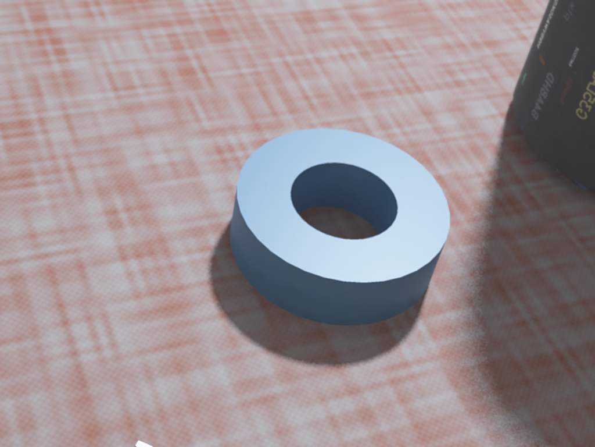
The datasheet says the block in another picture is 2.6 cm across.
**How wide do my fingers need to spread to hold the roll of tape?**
6 cm

